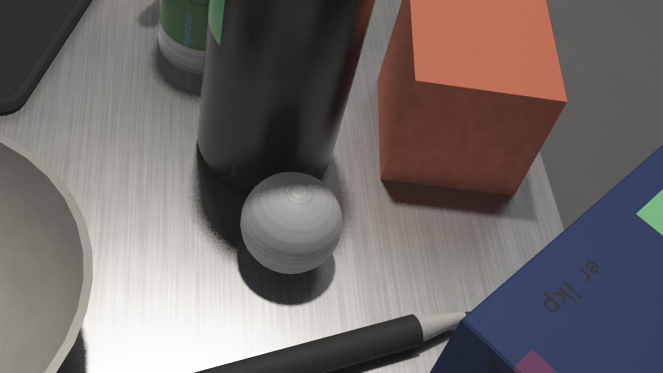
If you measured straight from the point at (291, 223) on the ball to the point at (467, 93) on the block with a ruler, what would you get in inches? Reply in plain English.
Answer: Measured point to point, the point at (291, 223) on the ball and the point at (467, 93) on the block are 3.5 inches apart.
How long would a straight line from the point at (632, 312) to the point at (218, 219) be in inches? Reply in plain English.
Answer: Between the point at (632, 312) and the point at (218, 219), the distance is 6.5 inches.
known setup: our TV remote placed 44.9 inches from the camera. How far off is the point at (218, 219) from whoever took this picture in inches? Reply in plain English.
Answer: Seen from the camera, the point at (218, 219) lies at a depth of 14.3 inches.
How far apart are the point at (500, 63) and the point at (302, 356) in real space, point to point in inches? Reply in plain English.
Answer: The 3D distance between the point at (500, 63) and the point at (302, 356) comes to 5.6 inches.
